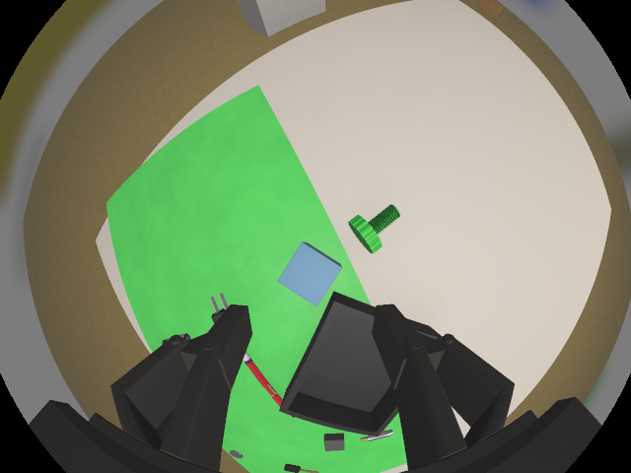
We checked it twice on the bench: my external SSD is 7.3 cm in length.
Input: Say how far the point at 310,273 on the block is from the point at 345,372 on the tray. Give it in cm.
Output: ~13.5 cm
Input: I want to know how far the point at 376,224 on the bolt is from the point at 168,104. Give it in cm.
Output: That's roughly 149.7 cm.
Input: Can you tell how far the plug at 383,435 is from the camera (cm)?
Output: Approximately 19.4 cm.
